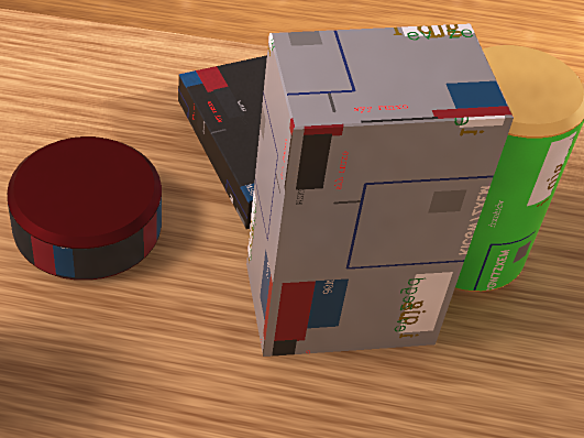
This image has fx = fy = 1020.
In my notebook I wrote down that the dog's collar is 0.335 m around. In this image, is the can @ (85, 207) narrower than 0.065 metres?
no
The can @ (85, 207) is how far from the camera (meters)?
0.548 metres
